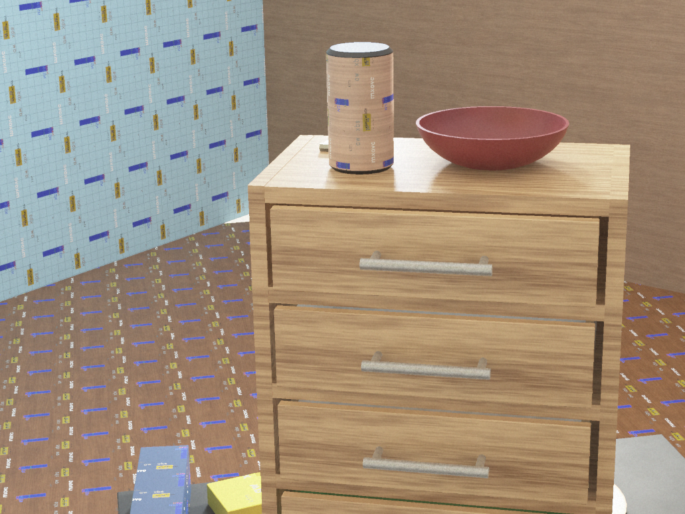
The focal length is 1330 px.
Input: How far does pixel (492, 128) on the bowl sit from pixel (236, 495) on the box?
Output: 0.63 m
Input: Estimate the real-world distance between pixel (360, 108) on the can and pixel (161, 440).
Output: 2.94 m
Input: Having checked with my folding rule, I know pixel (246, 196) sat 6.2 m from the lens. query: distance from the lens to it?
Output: 6.2 m
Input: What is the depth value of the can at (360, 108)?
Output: 1.27 m
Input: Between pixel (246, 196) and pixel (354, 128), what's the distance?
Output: 4.95 m
